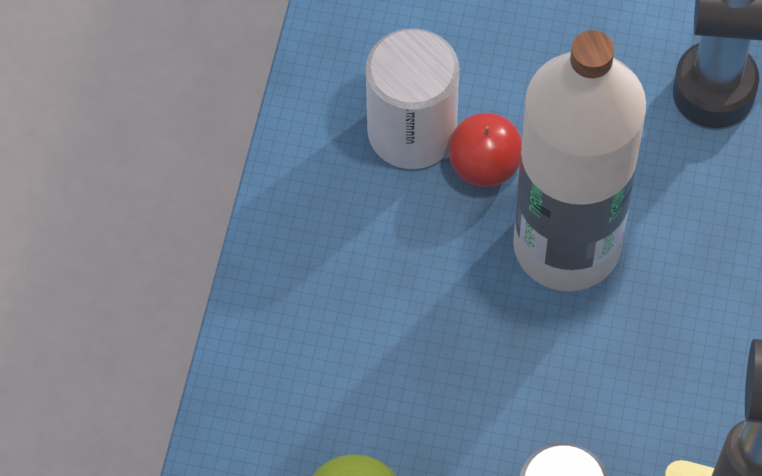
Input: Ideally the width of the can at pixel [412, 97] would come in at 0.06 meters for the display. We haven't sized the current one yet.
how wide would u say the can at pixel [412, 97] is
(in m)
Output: 0.07
